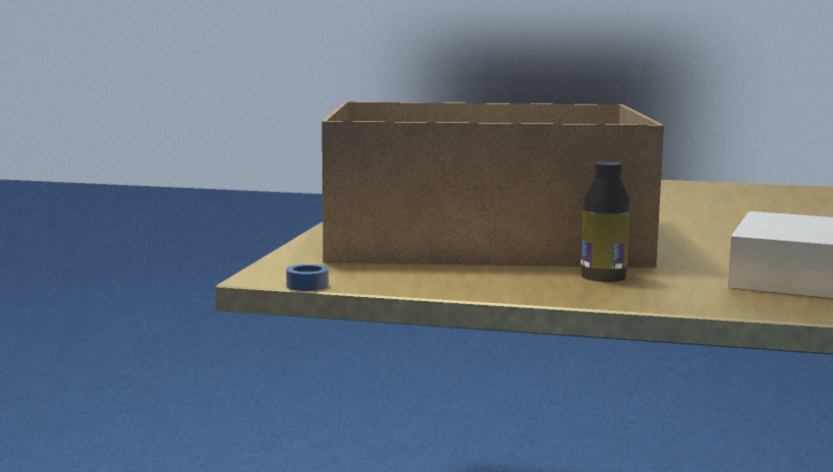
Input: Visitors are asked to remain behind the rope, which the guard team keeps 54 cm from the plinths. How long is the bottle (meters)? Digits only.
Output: 0.135
